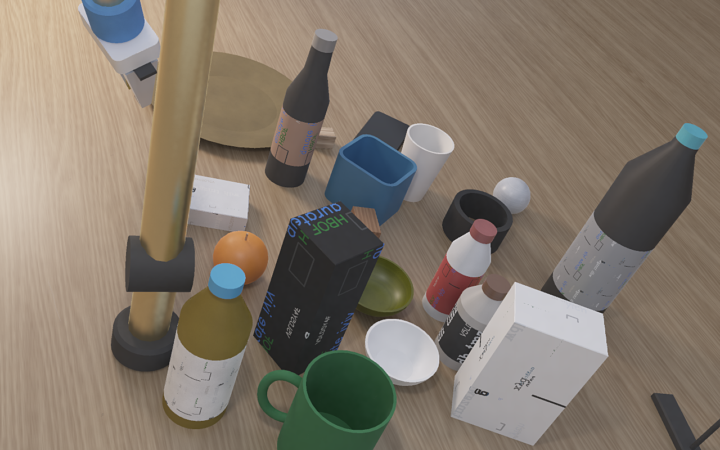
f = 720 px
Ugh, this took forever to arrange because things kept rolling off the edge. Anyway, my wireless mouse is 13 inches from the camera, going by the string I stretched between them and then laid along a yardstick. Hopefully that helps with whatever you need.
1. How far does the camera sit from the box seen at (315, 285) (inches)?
27.7
